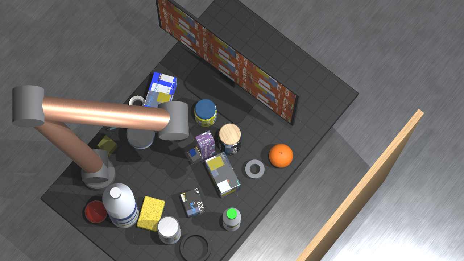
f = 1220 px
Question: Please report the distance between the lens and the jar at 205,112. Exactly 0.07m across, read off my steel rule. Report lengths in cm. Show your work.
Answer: True size: about 7.0 cm, as given
Opposite edges: (194, 112), (216, 112)
Apparent size = 216 - 194 = 22 px
Distance from the camera = focal length * true size / apparent size = 1220 * 7.0 / 22 = 388.2 cm
